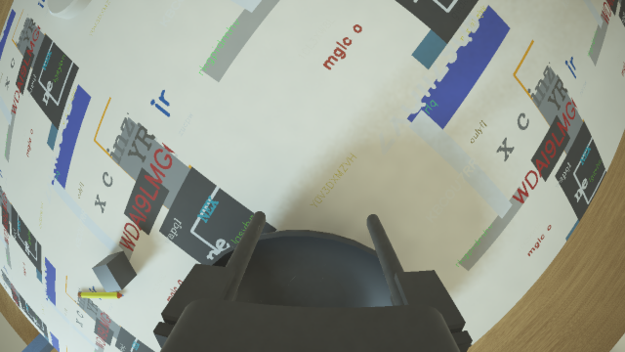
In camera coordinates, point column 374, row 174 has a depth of 0.2 m.
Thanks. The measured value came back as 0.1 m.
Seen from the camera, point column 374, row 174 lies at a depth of 0.1 m.
